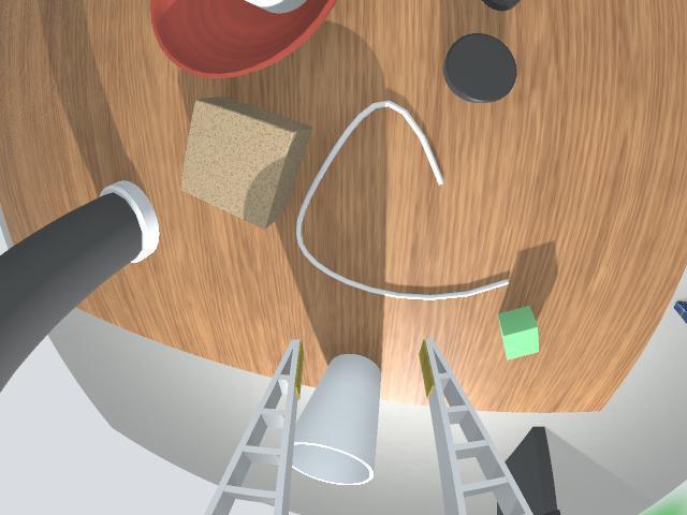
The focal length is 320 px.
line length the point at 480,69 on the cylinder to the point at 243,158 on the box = 15 cm
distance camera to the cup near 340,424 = 22 cm
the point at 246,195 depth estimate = 20 cm
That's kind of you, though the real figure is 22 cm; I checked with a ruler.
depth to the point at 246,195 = 22 cm
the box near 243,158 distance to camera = 21 cm
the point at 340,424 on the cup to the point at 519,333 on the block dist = 17 cm
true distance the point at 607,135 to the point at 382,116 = 18 cm
